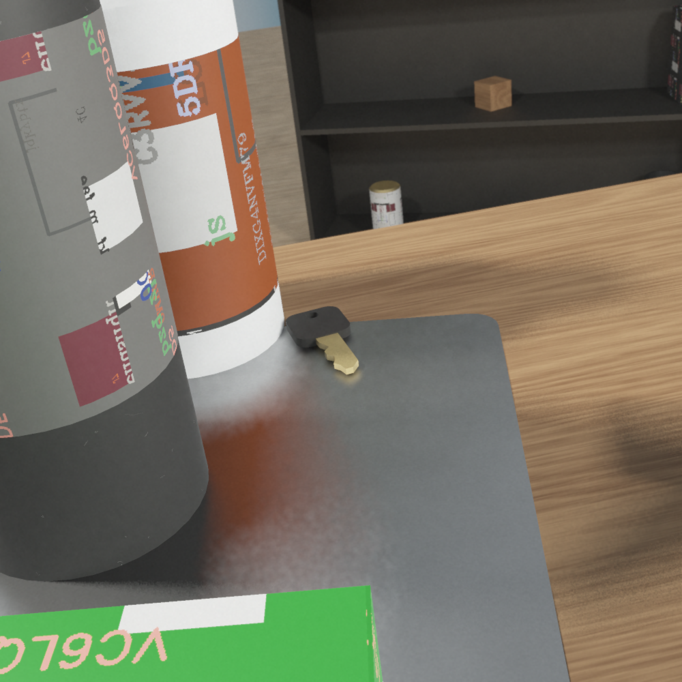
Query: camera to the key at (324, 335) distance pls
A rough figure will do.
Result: 28 cm
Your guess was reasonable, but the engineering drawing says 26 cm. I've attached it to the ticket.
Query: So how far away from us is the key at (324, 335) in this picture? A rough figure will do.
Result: 26 cm
